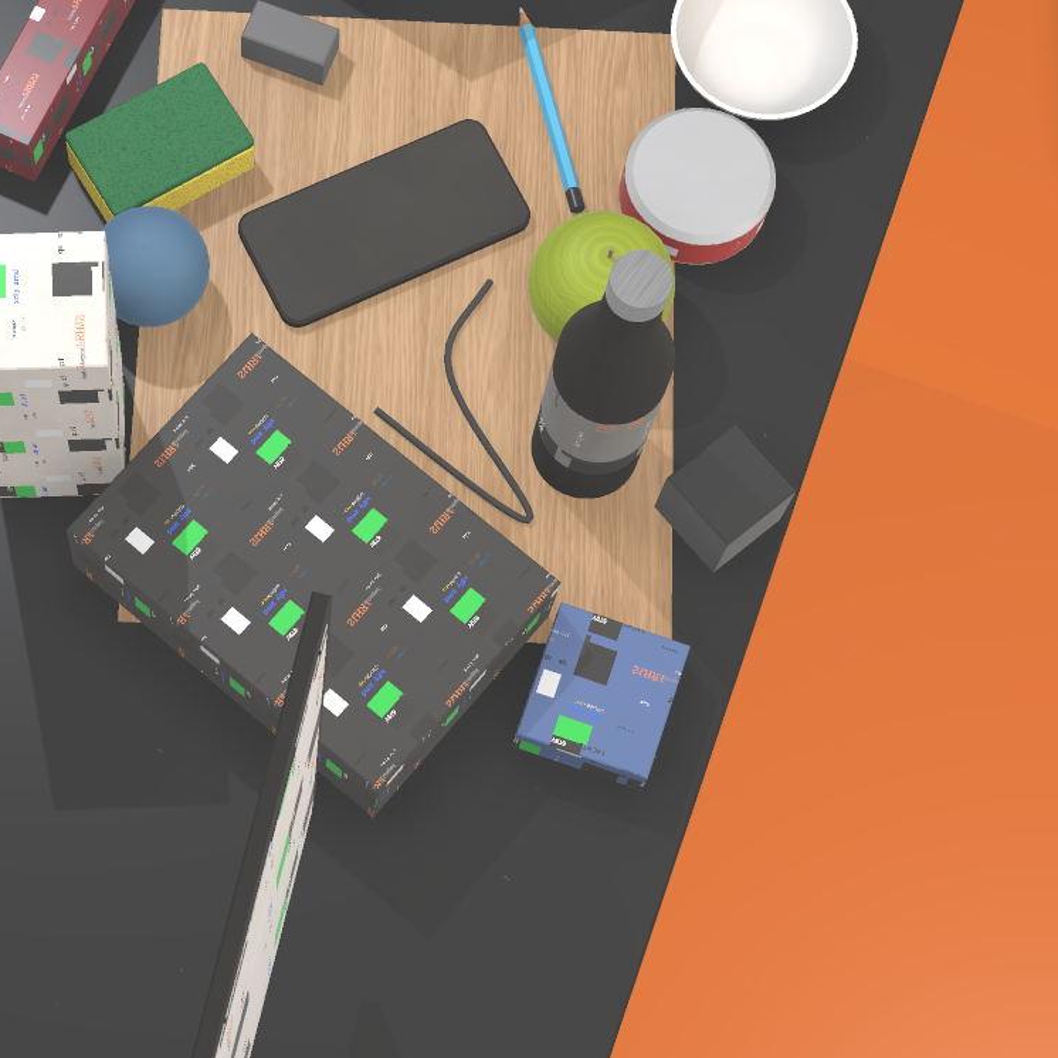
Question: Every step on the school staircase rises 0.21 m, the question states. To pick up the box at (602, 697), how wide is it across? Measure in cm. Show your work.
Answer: Distance from the camera ≈ 140.9 cm
Opposite edges: (537, 674), (666, 718)
Apparent size = √((666 − 537)² + (718 − 674)²) = 136 px
Focal length ≈ 2660 px
Actual size = distance from the camera × apparent size / focal length = 140.9 × 136 / 2660 = 7.2 cm
